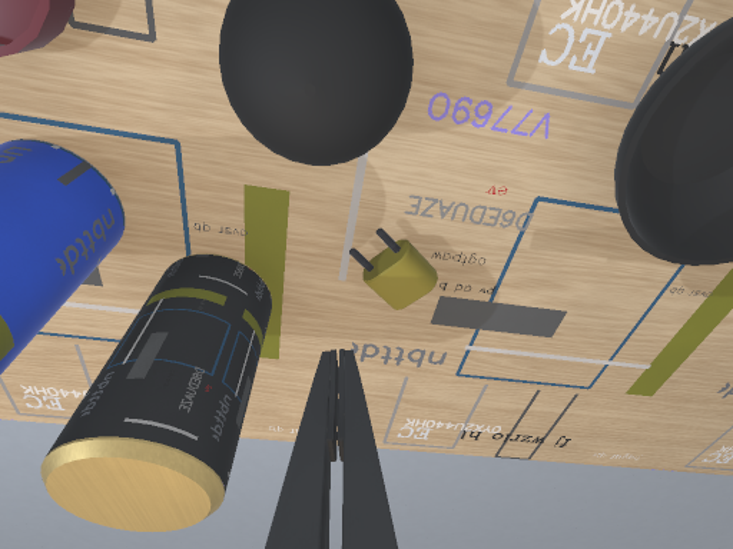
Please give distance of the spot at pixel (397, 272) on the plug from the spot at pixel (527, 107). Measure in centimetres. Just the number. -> 10
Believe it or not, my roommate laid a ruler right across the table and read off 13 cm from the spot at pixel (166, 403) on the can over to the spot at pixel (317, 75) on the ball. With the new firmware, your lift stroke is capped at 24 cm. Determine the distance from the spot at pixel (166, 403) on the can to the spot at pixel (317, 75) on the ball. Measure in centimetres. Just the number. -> 13
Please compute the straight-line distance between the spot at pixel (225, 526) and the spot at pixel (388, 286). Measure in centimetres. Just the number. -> 281.8
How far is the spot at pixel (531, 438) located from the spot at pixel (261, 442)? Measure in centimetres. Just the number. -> 181.7
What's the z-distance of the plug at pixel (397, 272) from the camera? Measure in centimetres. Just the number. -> 22.3
